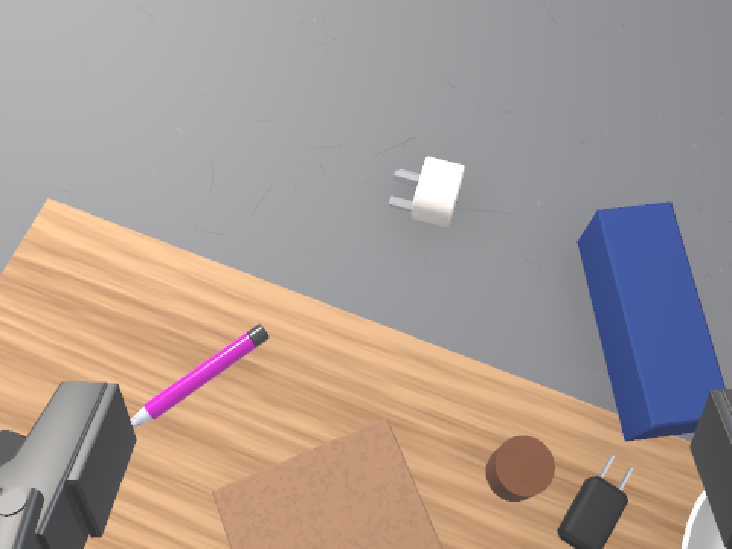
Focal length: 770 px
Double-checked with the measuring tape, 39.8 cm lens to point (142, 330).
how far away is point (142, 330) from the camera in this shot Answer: 39.8 cm
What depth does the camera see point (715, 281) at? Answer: 40.7 cm
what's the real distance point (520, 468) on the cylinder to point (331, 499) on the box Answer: 9.2 cm
